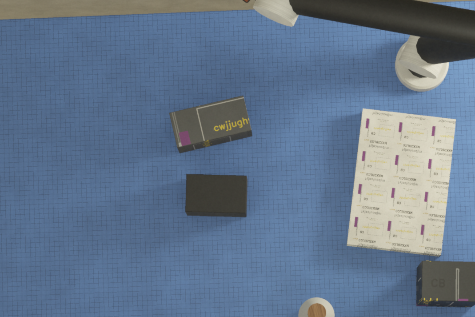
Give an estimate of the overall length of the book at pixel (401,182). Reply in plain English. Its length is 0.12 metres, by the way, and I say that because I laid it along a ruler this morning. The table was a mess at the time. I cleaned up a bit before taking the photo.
The true length of the book at pixel (401,182), not its pixel size, is 0.12 metres.
